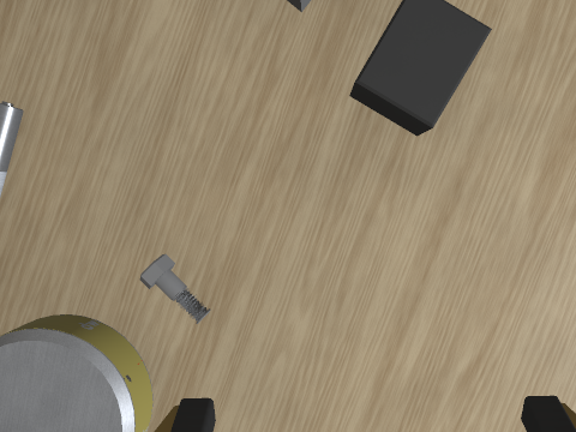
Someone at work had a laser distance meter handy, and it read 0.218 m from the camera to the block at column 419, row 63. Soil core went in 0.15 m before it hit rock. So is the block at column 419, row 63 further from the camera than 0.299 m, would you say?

no

